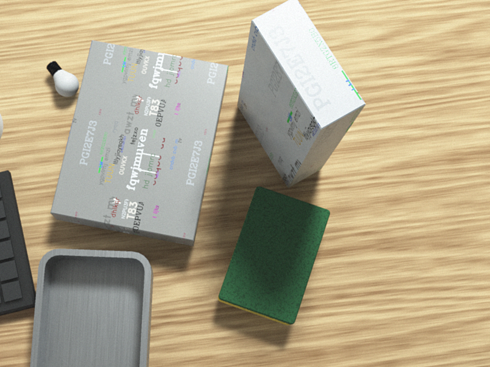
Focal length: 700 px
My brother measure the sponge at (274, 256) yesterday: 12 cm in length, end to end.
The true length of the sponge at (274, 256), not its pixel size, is 12 cm.
